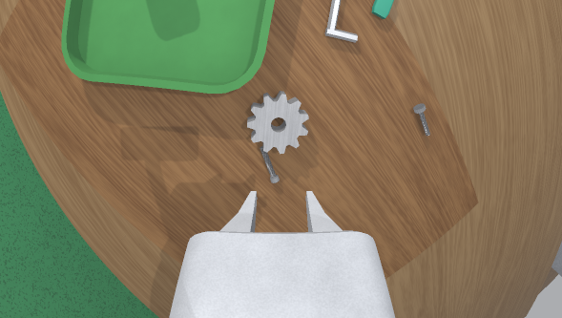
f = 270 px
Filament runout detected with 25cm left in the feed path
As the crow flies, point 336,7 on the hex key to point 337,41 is 3.5cm.
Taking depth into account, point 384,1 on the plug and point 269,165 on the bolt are 20.8cm apart.
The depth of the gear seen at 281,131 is 25.3cm.
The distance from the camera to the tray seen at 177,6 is 21.2cm.
